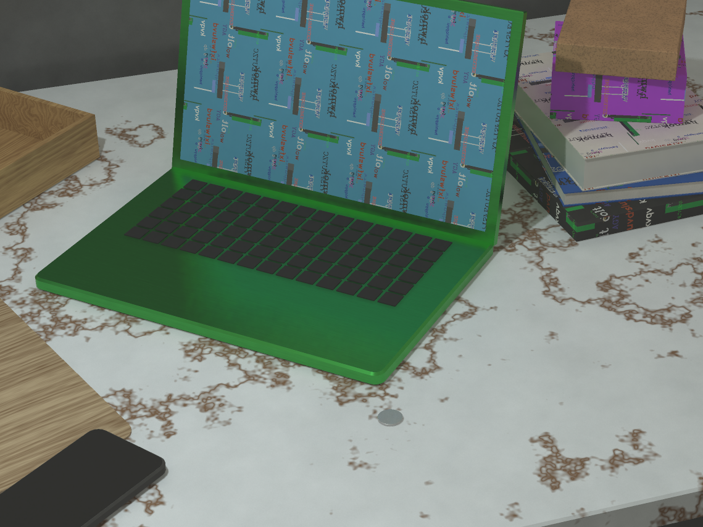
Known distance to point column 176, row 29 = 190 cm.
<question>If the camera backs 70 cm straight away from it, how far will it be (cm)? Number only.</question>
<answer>260</answer>
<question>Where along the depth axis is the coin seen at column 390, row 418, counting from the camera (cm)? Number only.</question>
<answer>130.6</answer>
